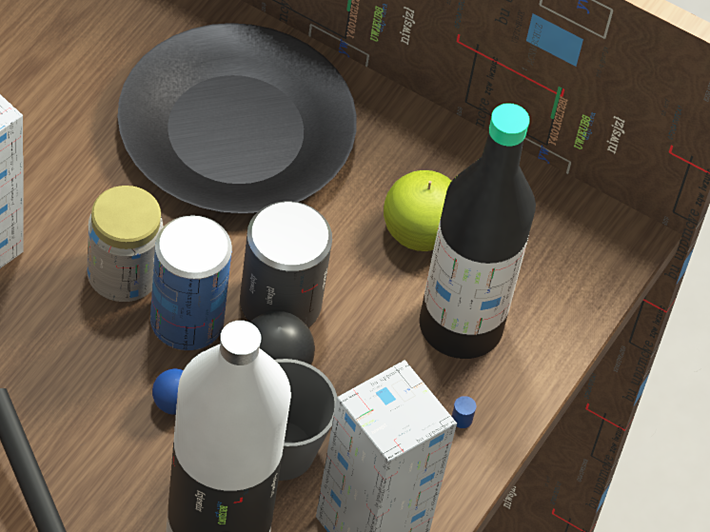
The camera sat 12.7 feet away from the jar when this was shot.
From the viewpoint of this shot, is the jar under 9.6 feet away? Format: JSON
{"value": false}
